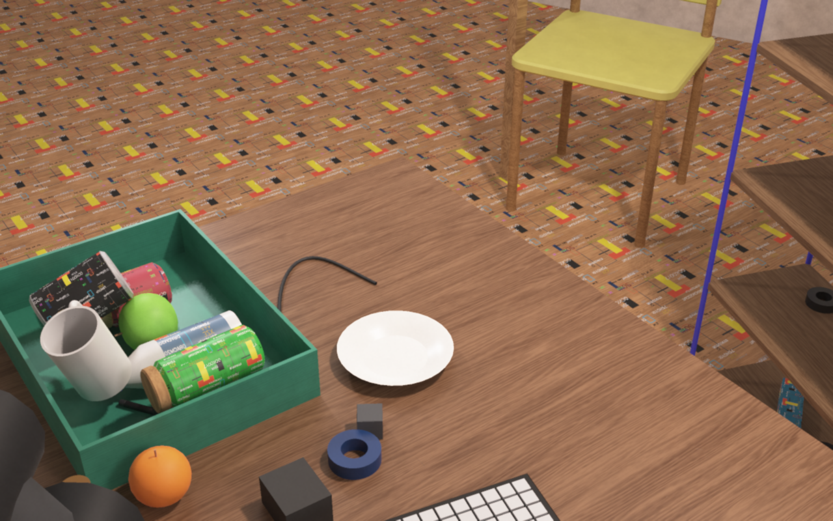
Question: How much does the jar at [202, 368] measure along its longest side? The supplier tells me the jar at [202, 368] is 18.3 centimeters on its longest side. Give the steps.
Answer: Actual span = 18.3 cm, as given
There's nothing to calculate: the length is 18.3 cm.
